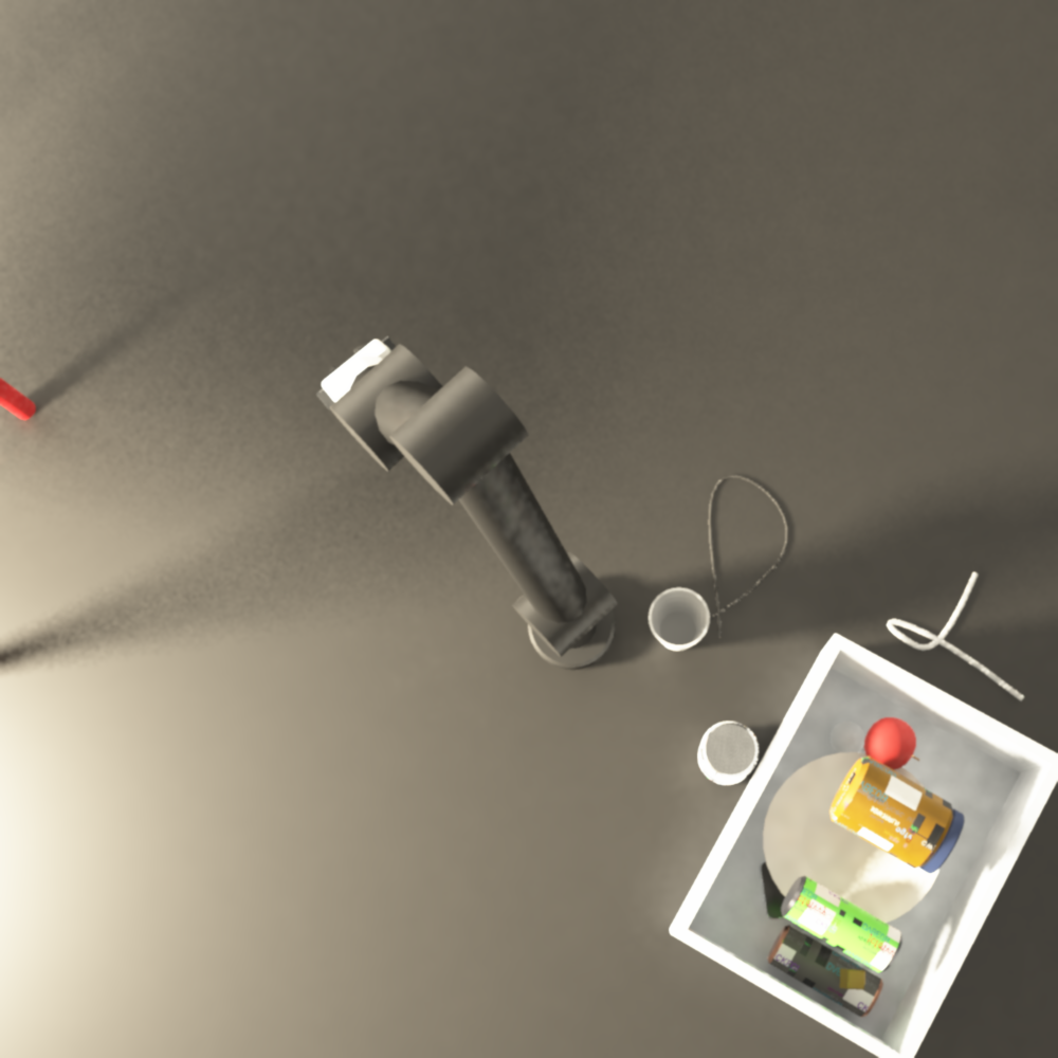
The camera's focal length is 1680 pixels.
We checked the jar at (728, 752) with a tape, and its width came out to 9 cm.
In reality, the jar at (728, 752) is 9 cm wide.
